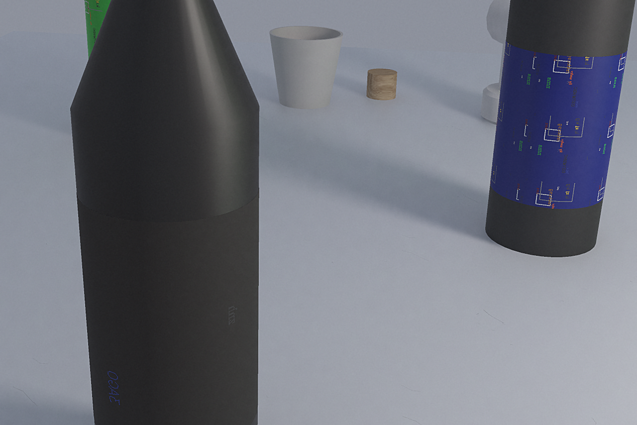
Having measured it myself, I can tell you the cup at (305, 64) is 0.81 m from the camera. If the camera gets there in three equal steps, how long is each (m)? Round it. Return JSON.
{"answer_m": 0.27}

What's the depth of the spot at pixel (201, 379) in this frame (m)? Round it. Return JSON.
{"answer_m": 0.3}

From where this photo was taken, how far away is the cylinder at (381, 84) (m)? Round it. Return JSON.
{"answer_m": 0.86}

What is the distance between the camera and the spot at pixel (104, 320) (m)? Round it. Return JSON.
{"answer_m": 0.29}

